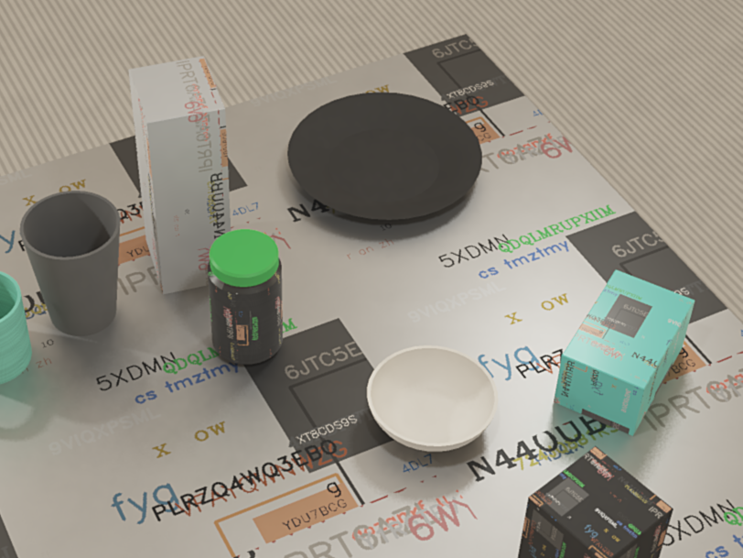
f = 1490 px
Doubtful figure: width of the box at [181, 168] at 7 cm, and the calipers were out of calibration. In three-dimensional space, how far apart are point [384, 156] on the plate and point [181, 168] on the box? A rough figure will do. ~31 cm
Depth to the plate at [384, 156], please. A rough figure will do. ~154 cm
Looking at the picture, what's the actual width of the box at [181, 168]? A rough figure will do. ~8 cm
